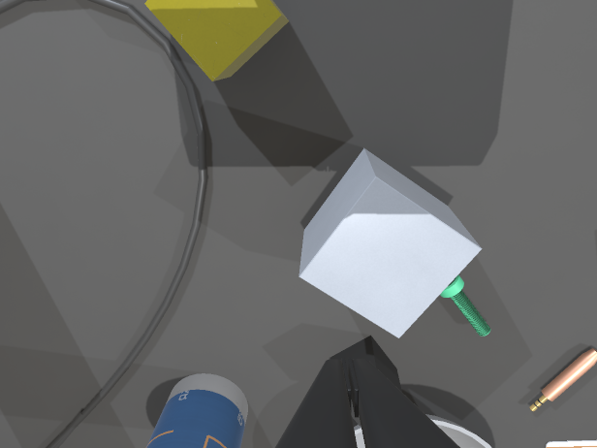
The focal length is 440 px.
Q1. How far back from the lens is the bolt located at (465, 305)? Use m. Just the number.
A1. 0.251

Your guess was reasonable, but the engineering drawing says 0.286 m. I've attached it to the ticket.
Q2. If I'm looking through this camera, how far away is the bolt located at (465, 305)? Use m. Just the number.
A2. 0.286

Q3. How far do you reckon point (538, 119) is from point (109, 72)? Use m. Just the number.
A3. 0.251

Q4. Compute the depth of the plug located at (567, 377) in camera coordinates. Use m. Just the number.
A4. 0.307

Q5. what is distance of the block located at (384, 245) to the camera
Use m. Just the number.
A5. 0.217

